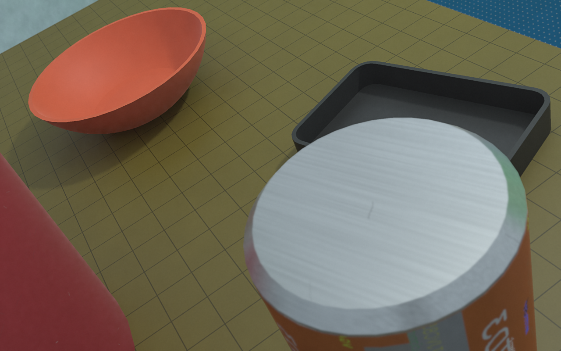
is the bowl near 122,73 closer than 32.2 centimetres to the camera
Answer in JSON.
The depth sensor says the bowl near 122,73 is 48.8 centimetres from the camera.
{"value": false}
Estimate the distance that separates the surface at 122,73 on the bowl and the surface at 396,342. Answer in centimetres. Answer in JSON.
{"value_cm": 40.7}
